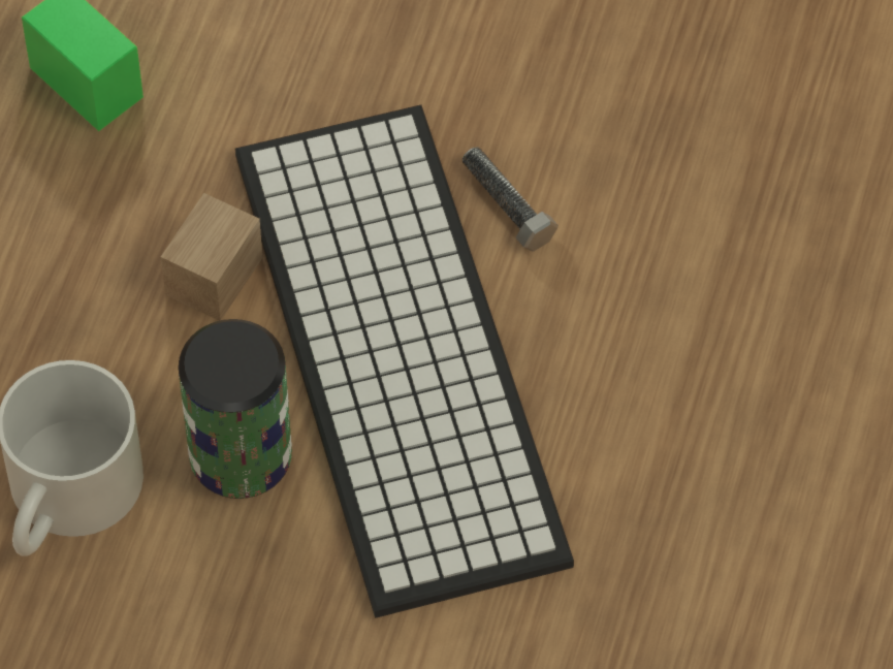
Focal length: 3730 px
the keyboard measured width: 0.13 metres
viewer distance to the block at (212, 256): 2.42 metres
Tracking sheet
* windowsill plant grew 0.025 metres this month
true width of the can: 0.07 metres
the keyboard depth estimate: 2.42 metres
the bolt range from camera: 2.48 metres
